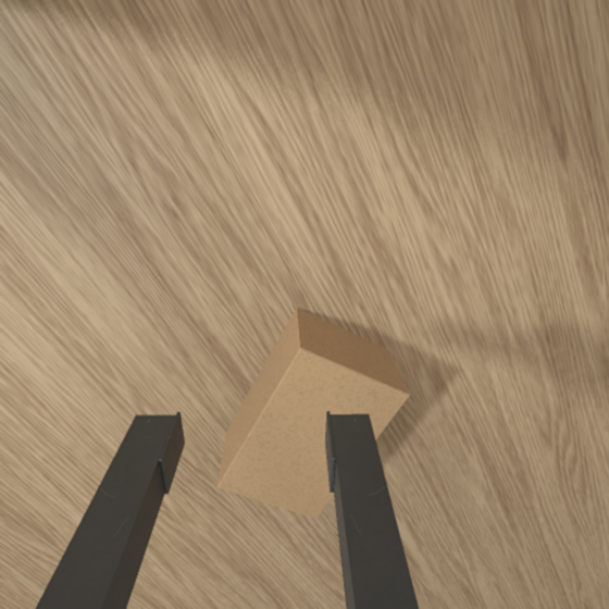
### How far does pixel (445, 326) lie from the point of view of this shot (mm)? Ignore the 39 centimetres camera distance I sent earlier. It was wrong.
306 millimeters or so.

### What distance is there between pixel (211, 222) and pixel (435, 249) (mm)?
154 millimeters

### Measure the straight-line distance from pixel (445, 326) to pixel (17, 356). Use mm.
My estimate is 320 millimeters.

